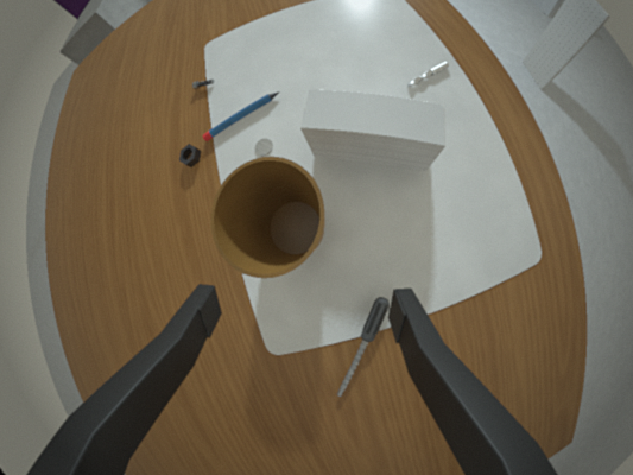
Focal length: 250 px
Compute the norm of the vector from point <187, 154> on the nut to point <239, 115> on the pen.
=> 8.8 cm
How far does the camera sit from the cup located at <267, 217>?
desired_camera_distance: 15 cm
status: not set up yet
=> 25.2 cm
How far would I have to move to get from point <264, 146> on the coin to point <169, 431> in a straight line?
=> 47.2 cm
